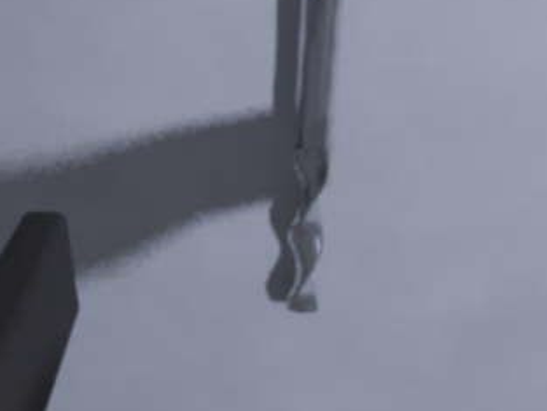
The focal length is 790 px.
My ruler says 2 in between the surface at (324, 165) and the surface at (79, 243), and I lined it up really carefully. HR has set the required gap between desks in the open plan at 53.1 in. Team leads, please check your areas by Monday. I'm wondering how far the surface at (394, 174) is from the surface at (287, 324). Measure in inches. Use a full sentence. The straight-line distance between the surface at (287, 324) and the surface at (394, 174) is 1.6 in.
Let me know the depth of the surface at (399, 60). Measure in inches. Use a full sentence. The distance between the lens and the surface at (399, 60) is 5.2 in.
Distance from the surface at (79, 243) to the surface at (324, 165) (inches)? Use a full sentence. Measured in 3D, the distance from the surface at (324, 165) to the surface at (79, 243) is 2 in.
